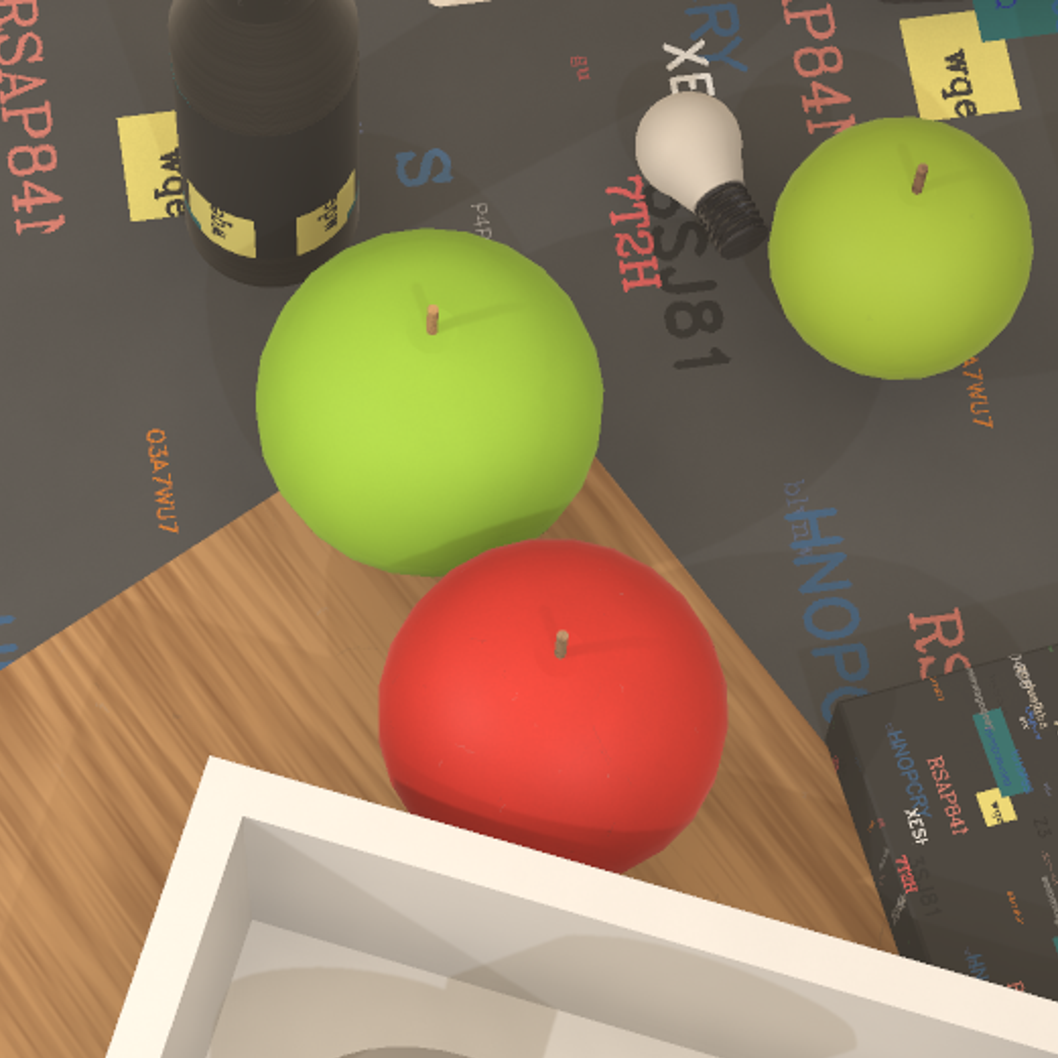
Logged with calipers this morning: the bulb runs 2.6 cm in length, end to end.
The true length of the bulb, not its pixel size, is 2.6 cm.
